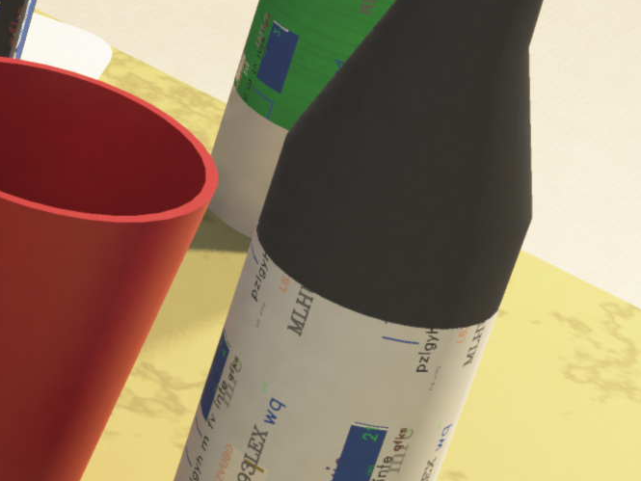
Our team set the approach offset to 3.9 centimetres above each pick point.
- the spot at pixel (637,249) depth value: 296 centimetres
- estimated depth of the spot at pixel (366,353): 67 centimetres
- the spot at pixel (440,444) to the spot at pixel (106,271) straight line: 9 centimetres
